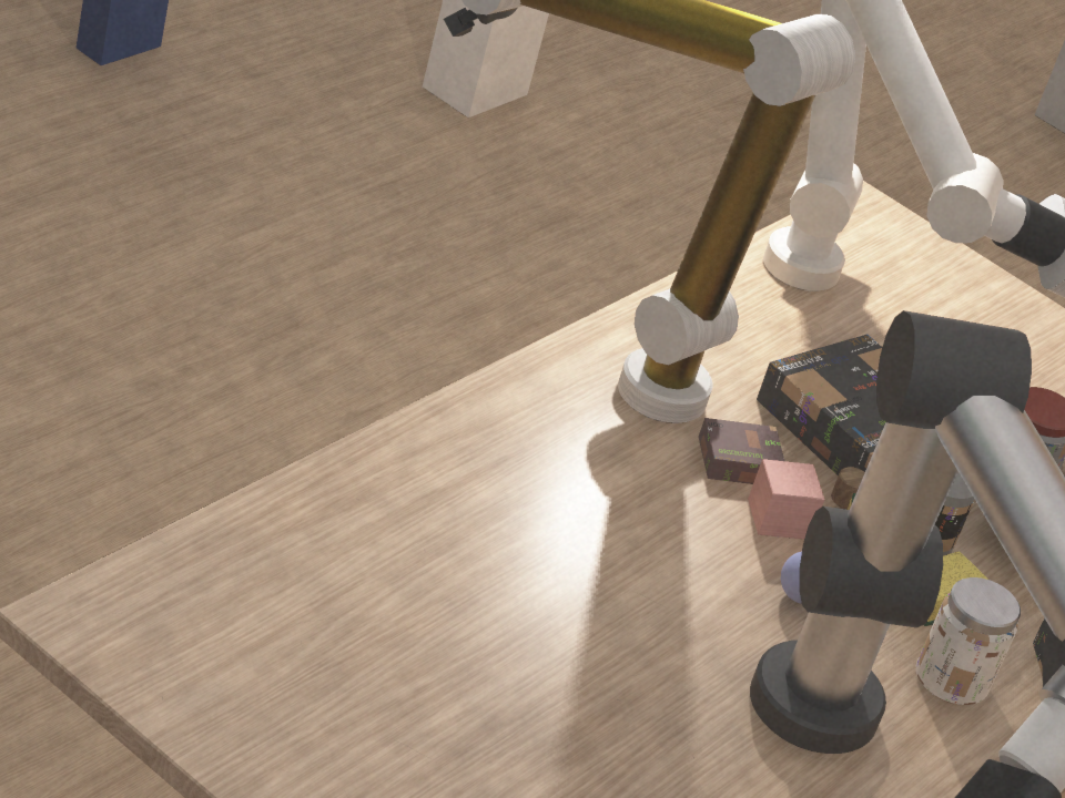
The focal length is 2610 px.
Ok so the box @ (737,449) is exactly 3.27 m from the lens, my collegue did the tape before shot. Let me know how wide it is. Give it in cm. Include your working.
Distance from the camera ~ 327.0 cm, as given
Edge pixels: (702, 447), (783, 457)
Size in pixels = sqrt((783 - 702)**2 + (457 - 447)**2) = 82 px
Physical size = distance from the camera * size in pixels / focal length = 327.0 * 82 / 2610 = 10.3 cm
